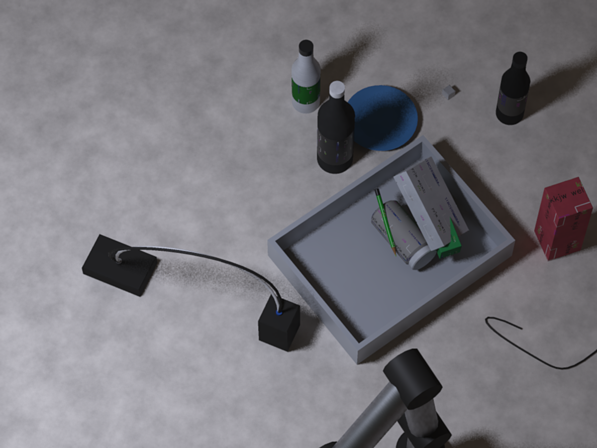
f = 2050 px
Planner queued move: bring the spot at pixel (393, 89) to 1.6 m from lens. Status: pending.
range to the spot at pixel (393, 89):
4.3 m
